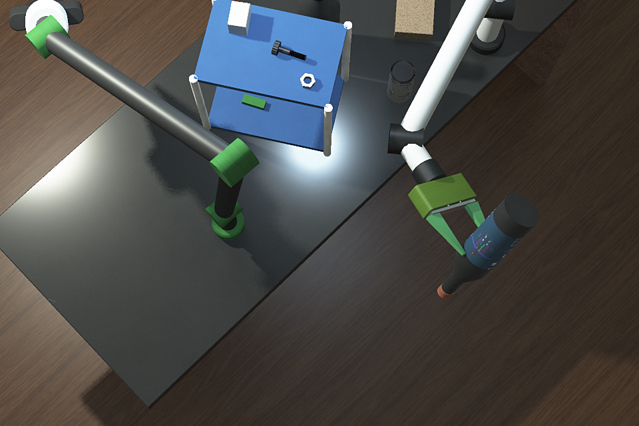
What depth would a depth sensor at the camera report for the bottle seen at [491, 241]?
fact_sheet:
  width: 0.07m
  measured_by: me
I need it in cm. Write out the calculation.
Actual size = 7.0 cm (from the question)
Opposite edges: (471, 235), (499, 261)
Apparent size = √((499 - 471)² + (261 - 235)²) = 38 px
Focal length ≈ 1200 px
Distance from the camera = focal length × actual size / apparent size = 1200 × 7.0 / 38 = 221.1 cm
